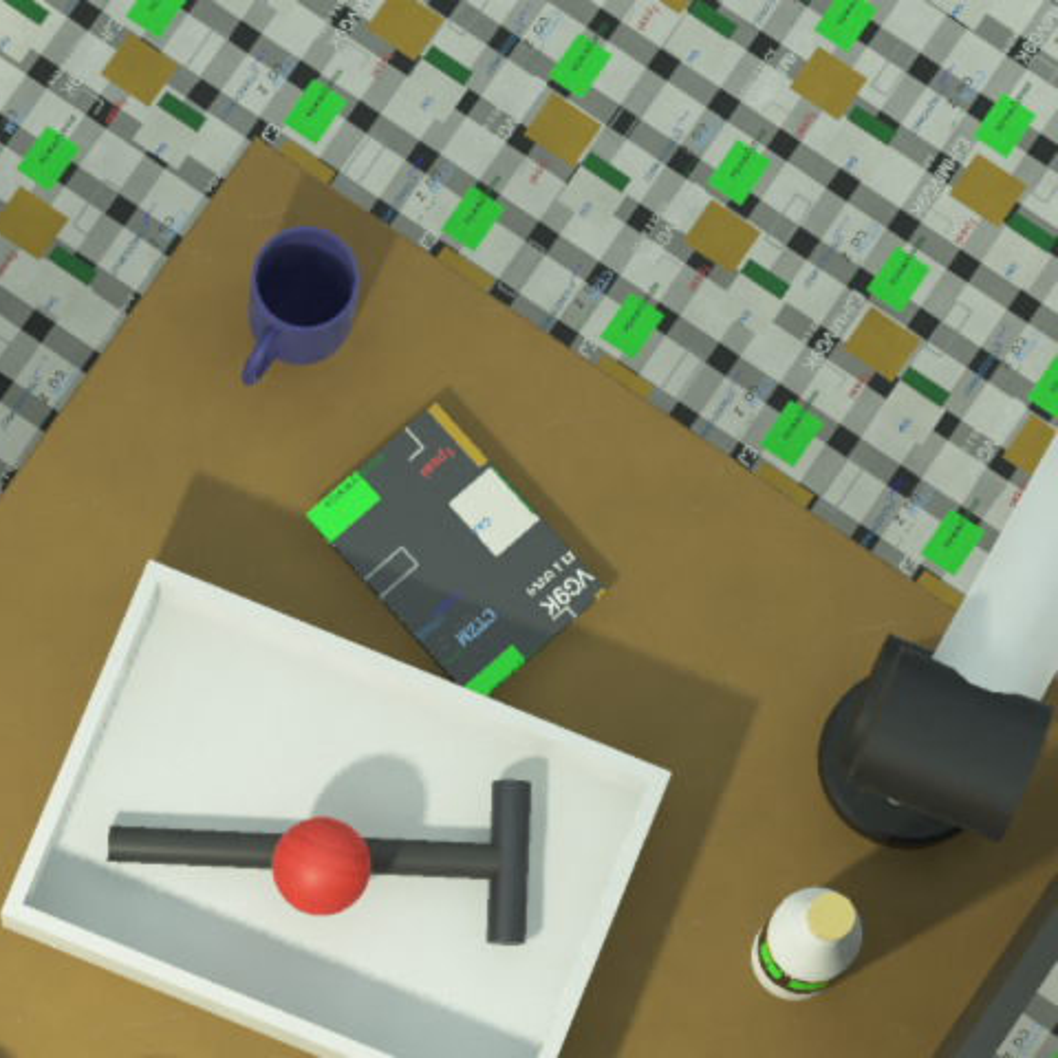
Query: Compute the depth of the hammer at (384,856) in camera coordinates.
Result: about 15.3 ft
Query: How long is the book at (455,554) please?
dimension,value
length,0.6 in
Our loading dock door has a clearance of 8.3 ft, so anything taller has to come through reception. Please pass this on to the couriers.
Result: It looks closer to 0.6 ft, so I'd double-check that 0.6 in.
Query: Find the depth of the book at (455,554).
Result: about 15.5 ft
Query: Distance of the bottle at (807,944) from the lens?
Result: about 14.8 ft
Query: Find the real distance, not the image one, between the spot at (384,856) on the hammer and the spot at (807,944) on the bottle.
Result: about 1 ft
